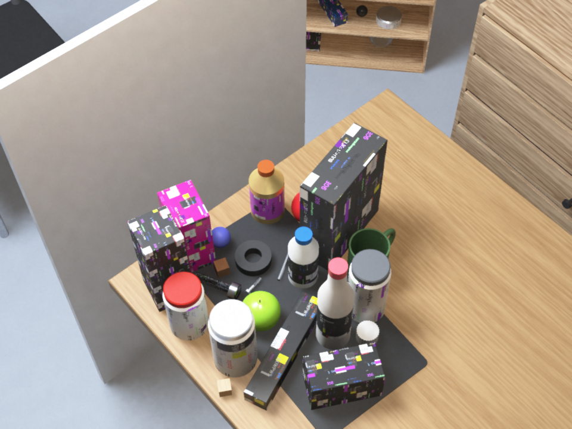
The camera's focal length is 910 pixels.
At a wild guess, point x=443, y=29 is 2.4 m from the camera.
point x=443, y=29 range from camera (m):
3.3
